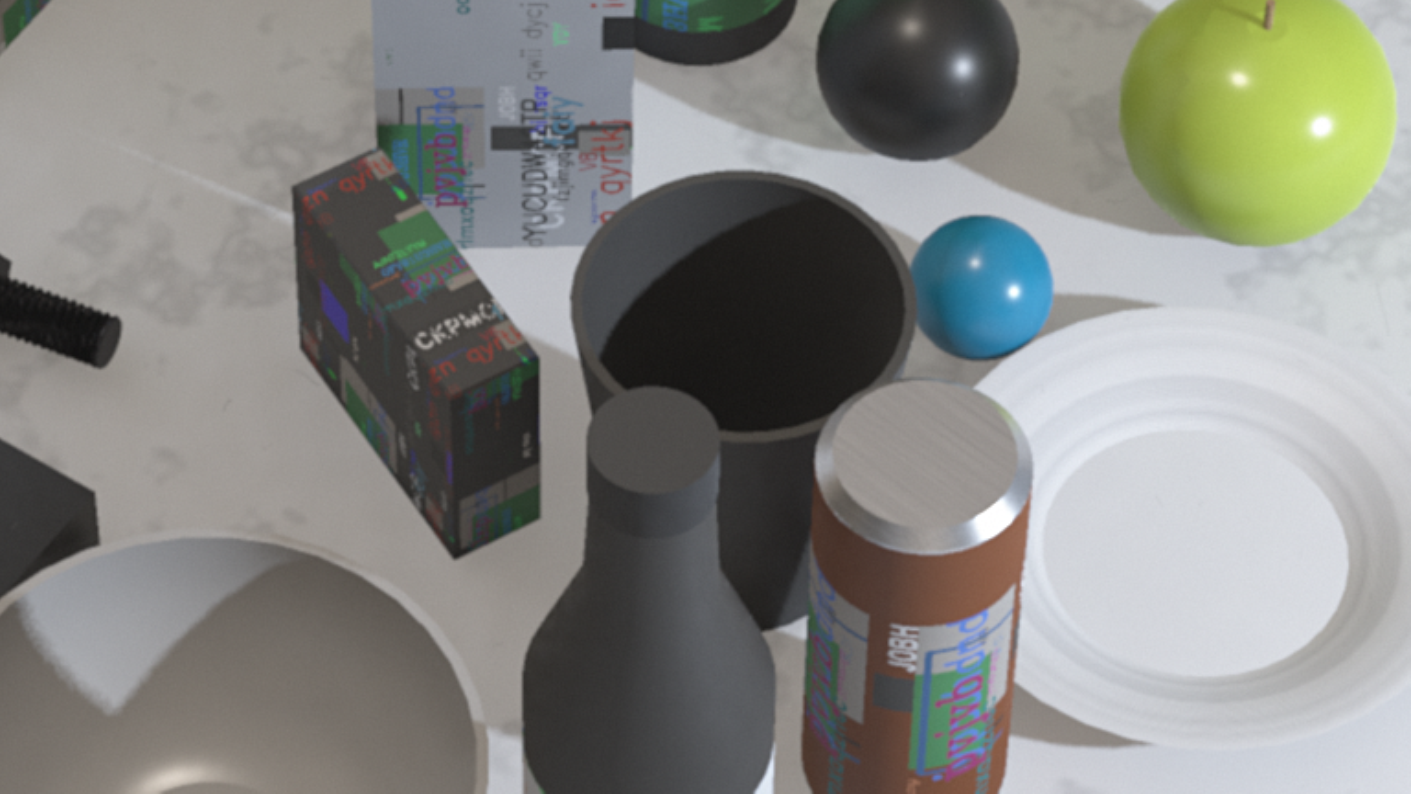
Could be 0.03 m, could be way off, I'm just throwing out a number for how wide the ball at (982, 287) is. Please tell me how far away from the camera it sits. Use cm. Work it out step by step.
True size ≈ 3.7 cm
Edge pixels: (917, 296), (1052, 278)
Size in the image = √((1052 − 917)² + (296 − 278)²) = 136 px
Focal length ≈ 6260 px
Distance = focal length × true size / size in the image = 6260 × 3.7 / 136 = 170.3 cm
